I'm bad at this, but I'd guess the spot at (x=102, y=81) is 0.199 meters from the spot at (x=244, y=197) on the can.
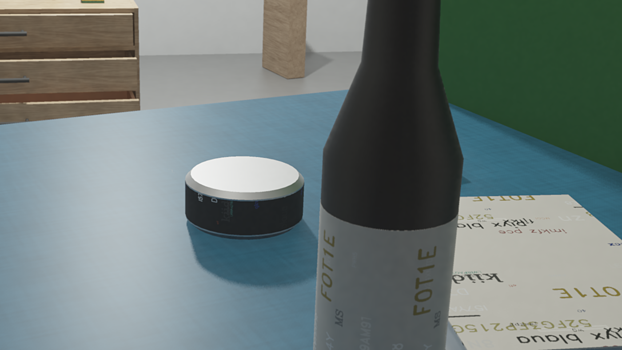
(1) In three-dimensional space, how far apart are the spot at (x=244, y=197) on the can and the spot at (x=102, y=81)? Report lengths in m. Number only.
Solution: 1.761
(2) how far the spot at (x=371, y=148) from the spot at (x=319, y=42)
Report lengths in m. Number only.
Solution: 3.918
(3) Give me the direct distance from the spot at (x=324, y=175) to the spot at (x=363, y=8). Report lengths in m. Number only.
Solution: 3.933
